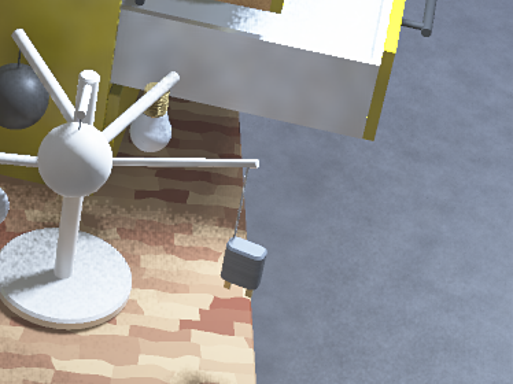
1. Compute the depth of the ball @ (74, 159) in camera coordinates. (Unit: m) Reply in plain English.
The depth is 1.74 meters.
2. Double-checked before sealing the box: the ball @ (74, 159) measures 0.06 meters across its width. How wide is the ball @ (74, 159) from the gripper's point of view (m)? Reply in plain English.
0.06 meters
